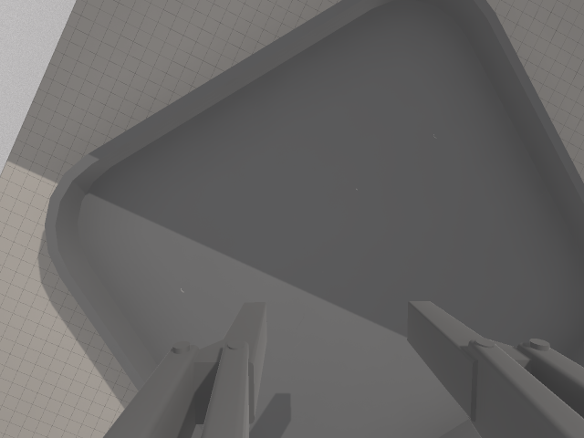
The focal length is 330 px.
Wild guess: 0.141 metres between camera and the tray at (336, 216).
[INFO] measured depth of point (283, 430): 0.224 metres
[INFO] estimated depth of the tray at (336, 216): 0.216 metres
